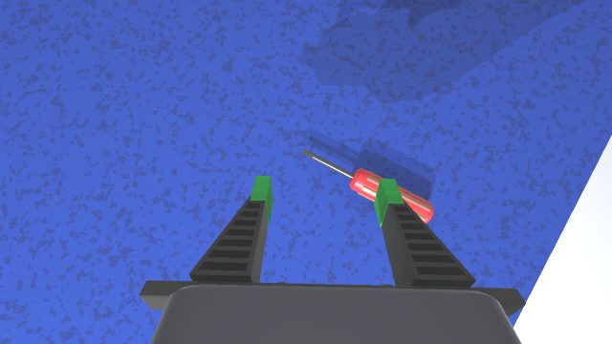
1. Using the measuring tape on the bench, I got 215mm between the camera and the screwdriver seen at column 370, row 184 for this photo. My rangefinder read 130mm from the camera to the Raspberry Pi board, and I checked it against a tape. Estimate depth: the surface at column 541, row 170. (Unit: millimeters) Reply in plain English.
That's 240mm.
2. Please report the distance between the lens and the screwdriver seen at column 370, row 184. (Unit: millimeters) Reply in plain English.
No need to estimate: it's 215mm.
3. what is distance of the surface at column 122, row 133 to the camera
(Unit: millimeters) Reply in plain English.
That's 241mm.
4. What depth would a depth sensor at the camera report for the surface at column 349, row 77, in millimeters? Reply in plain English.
The camera is 251mm from the surface at column 349, row 77.
